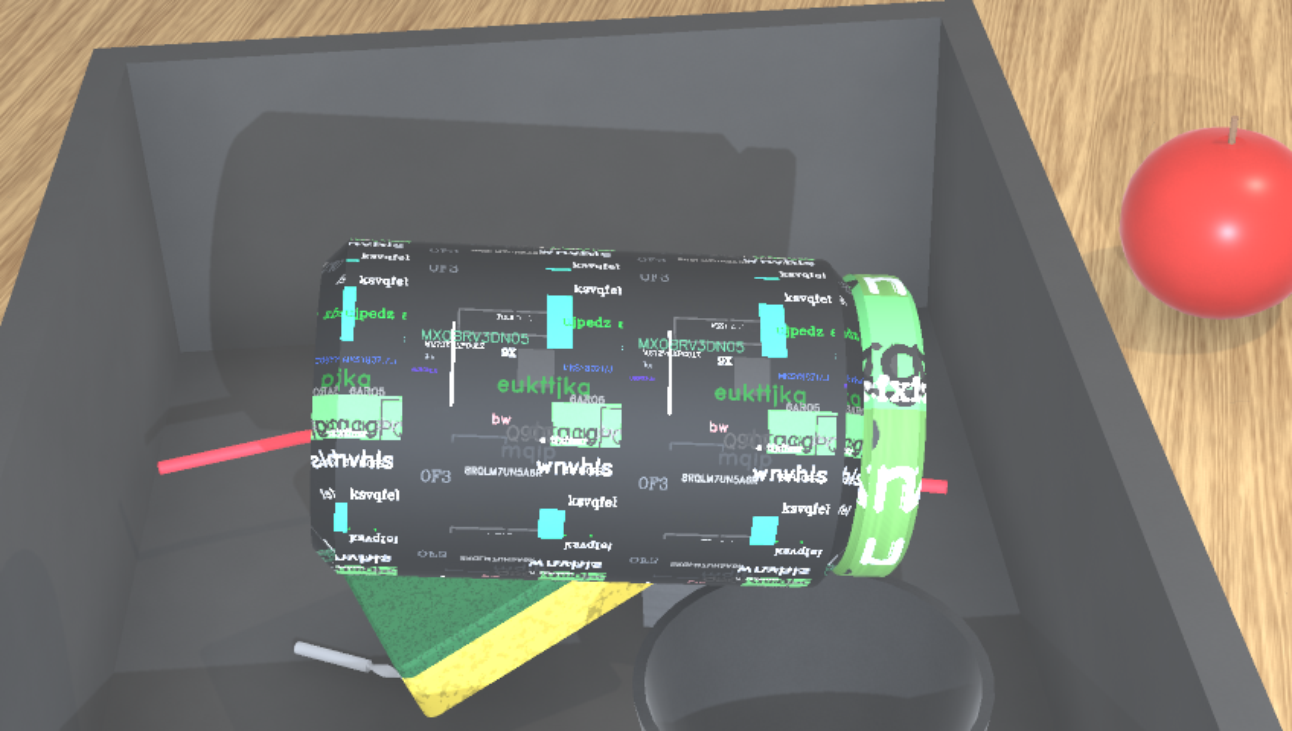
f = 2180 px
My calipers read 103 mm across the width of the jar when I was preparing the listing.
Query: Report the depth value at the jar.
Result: 647 mm
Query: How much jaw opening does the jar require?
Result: 103 mm
